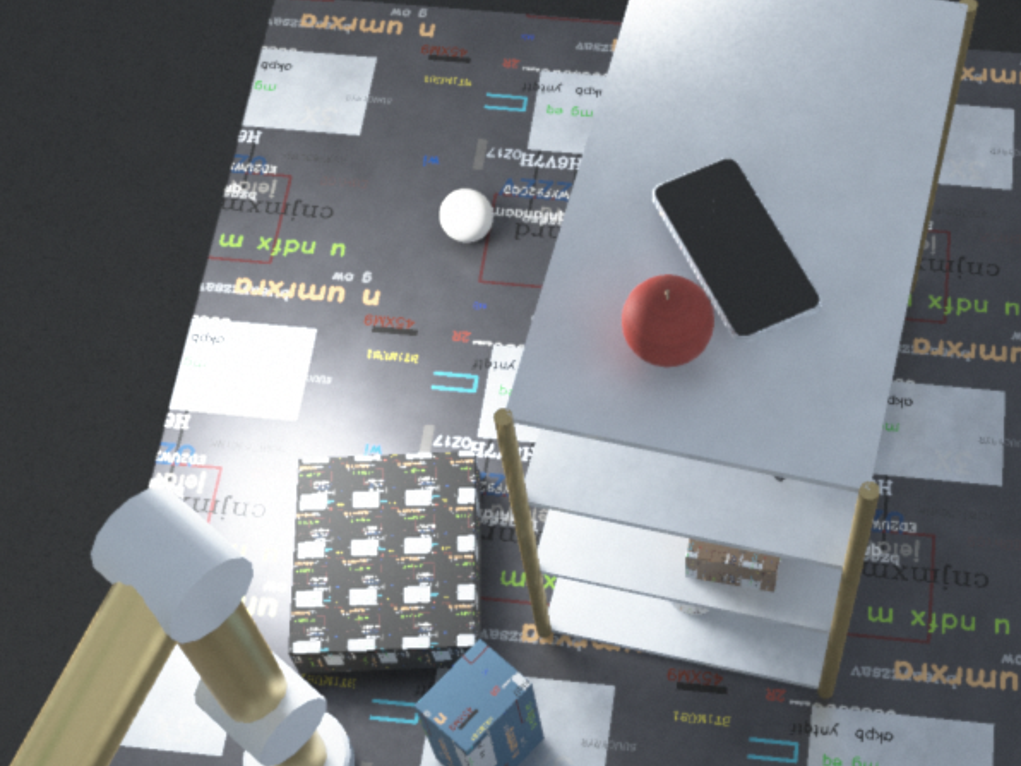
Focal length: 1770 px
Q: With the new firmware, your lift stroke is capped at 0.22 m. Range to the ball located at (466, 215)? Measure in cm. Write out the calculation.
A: True size ≈ 5.5 cm
Edge pixels: (441, 215), (492, 215)
Apparent size = 492 - 441 = 51 px
Depth = focal length × true size / apparent size = 1770 × 5.5 / 51 = 190.9 cm
